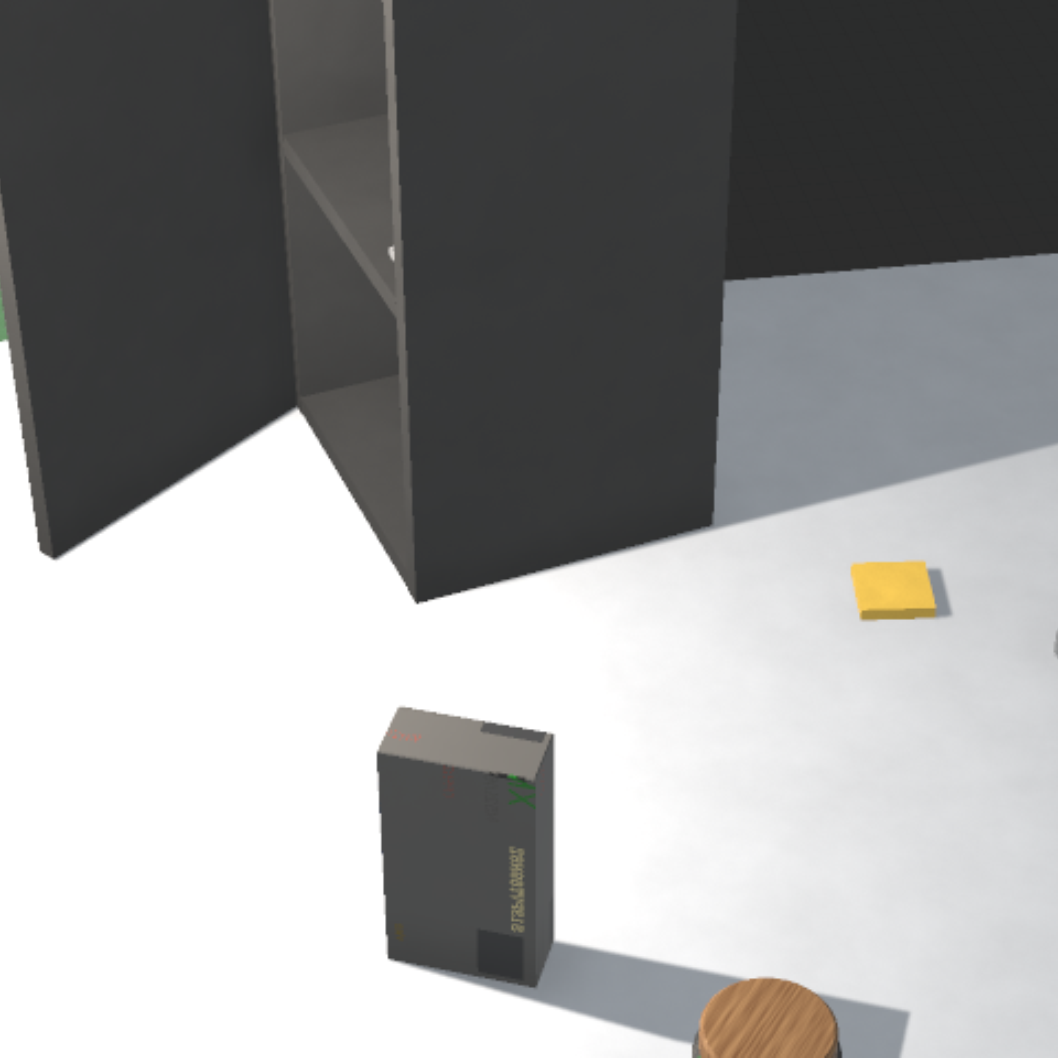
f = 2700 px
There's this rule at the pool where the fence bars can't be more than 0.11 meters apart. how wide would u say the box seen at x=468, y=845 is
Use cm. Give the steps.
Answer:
Depth ≈ 147.2 cm
Endpoints: (382, 846), (552, 846)
Apparent span = 552 - 382 = 170 px
Actual span = depth × apparent span / focal length = 147.2 × 170 / 2700 = 9.3 cm
